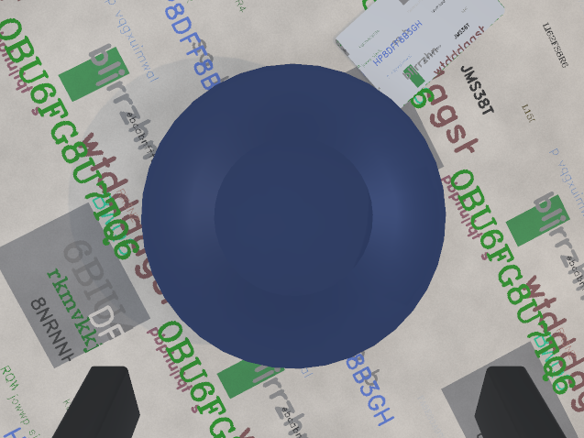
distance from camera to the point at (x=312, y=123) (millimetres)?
236

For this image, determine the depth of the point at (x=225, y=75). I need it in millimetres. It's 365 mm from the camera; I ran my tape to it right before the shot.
365

